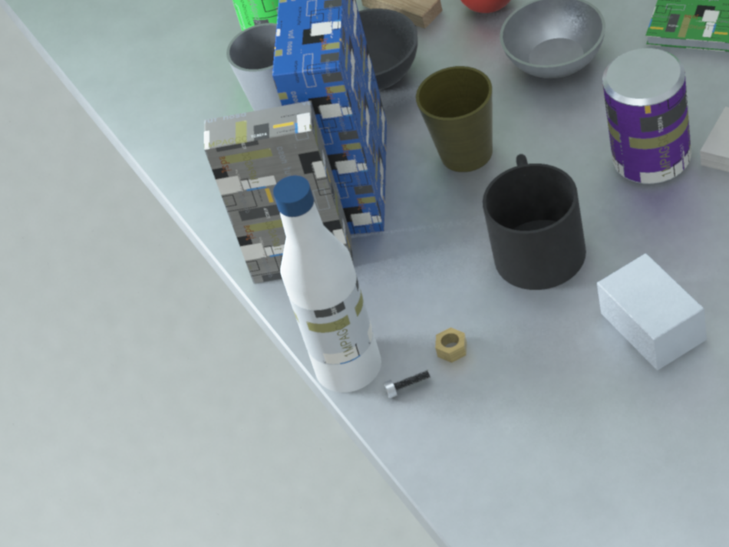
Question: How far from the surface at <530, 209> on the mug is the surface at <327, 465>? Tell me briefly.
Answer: About 0.95 meters, straight-line.

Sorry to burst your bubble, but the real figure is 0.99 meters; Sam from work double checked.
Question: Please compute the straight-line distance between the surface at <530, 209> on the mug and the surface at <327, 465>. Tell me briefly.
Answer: It's 0.99 meters, as stated.

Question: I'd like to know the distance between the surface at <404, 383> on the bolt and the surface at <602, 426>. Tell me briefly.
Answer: Straight line: 0.18 meters.

